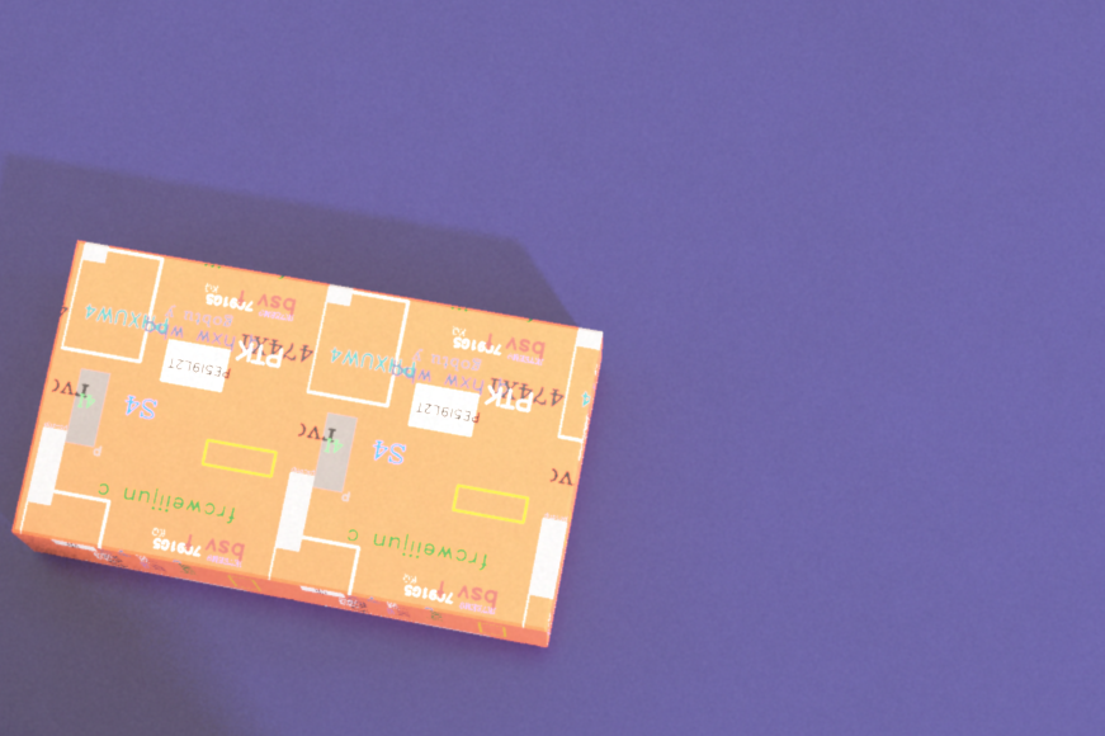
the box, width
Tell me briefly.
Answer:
The width of the box is 3.2 inches.
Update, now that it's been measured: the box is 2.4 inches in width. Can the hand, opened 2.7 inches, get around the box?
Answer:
yes
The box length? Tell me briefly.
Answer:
The longest visible dimension of the box is 4.1 inches.
